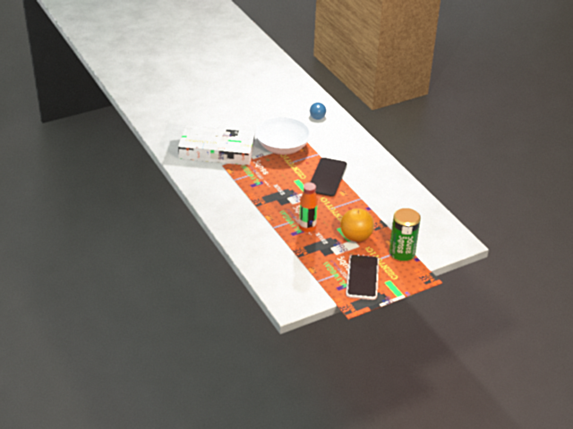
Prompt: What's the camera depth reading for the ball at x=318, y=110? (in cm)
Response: The depth is 289 centimetres.

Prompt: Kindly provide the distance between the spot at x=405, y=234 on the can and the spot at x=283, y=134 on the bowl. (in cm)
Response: My estimate is 60 centimetres.

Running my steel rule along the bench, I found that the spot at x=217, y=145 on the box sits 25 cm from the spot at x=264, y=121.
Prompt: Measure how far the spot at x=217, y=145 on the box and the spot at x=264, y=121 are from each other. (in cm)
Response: 25 centimetres

